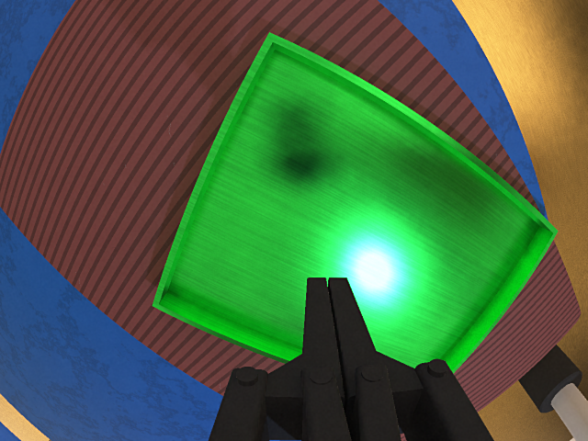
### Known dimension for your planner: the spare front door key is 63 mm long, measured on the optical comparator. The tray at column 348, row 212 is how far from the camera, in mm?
209 mm.

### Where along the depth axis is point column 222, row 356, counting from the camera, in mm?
256 mm.

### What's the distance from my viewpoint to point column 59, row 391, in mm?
297 mm.

